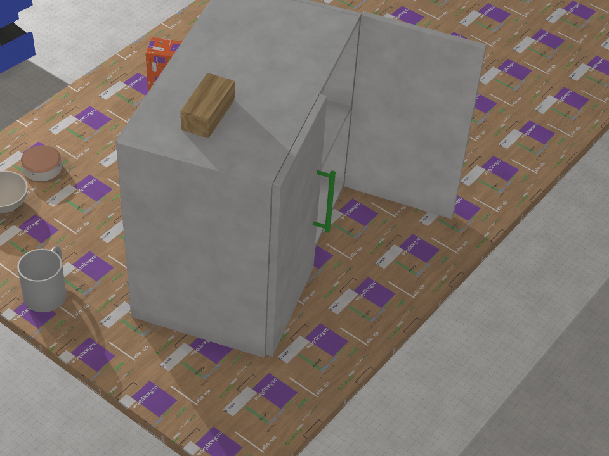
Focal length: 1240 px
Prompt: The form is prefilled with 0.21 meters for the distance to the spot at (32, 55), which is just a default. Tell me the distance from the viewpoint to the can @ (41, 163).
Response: about 2.67 meters

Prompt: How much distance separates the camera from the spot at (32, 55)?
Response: about 3.76 meters

